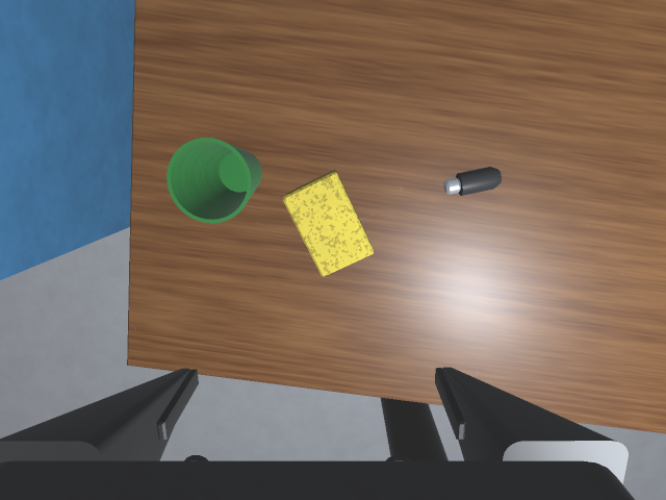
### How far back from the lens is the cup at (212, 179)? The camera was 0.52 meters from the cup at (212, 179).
0.52 meters

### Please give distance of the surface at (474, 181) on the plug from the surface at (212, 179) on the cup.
0.321 meters

